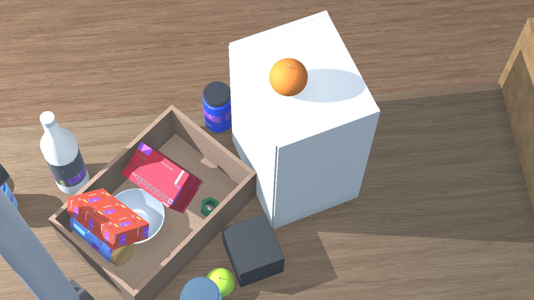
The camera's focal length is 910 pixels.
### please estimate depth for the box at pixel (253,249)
around 1.96 meters

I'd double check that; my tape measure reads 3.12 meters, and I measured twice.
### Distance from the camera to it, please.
3.12 meters

